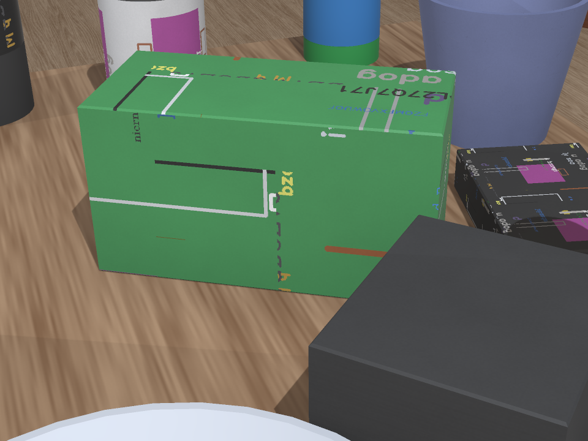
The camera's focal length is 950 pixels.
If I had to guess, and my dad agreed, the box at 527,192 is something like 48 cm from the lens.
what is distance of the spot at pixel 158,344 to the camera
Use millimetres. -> around 362 mm
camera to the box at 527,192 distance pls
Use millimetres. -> around 418 mm
